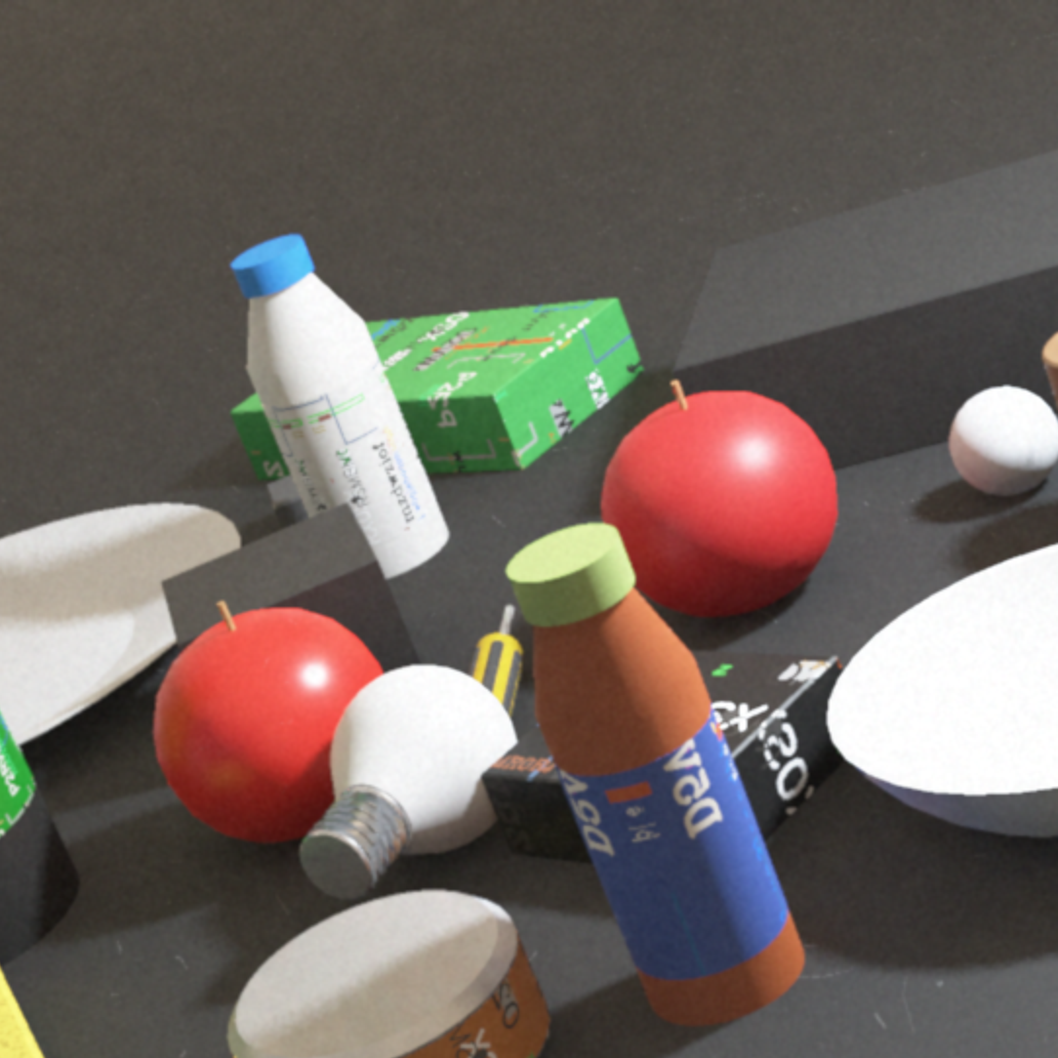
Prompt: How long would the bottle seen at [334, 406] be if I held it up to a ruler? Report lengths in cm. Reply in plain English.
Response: The span of the bottle seen at [334, 406] along its longest direction is 14.2 centimeters.

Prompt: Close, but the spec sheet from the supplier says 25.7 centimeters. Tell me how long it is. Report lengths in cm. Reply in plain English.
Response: The overall length of the bottle seen at [334, 406] works out to 25.7 centimeters.

